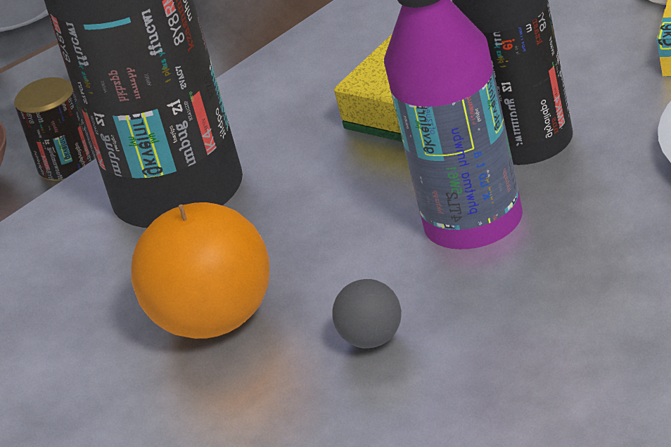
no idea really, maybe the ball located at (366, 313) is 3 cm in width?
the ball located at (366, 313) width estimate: 4 cm
